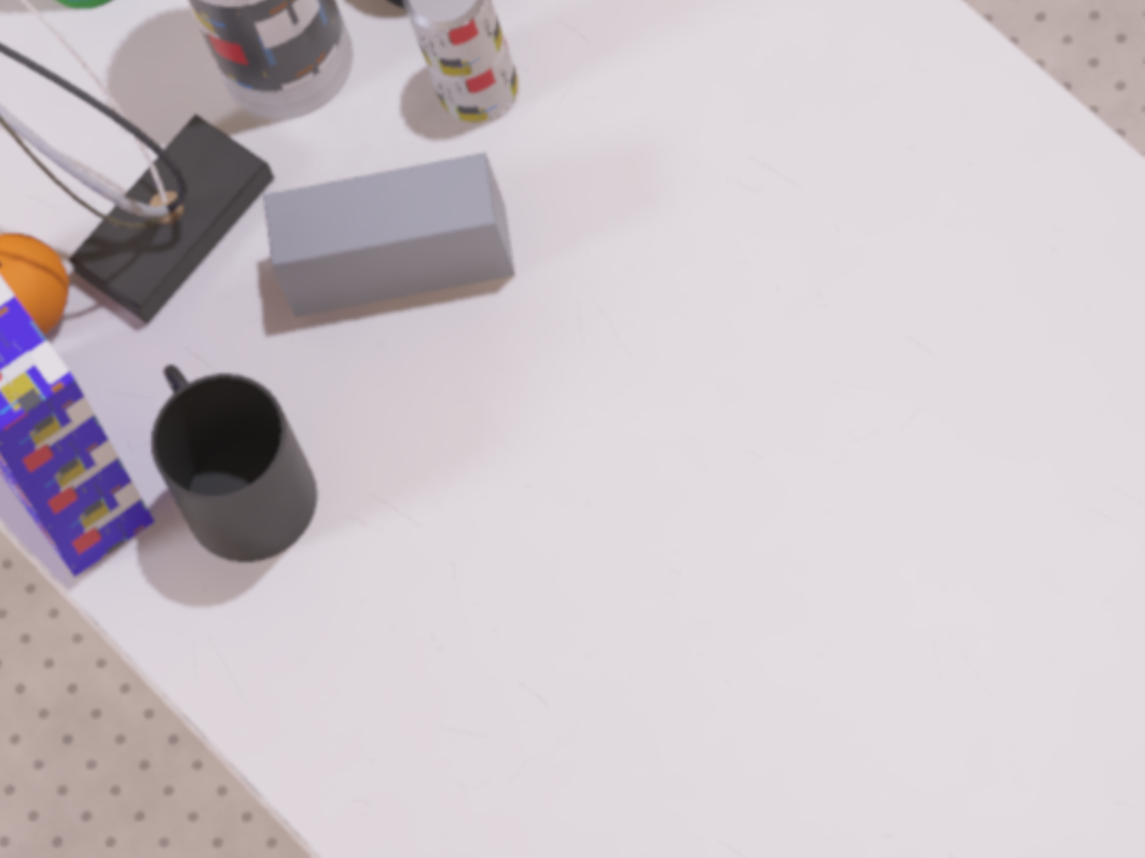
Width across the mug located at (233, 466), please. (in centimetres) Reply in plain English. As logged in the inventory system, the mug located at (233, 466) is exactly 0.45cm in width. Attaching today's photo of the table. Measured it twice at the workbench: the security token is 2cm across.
About 9cm, going by the photo. Is 0.45cm a typo?
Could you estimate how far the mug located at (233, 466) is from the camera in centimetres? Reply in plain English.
Estimated at 343cm.
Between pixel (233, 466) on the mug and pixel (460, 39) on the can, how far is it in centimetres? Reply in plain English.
approx 31cm
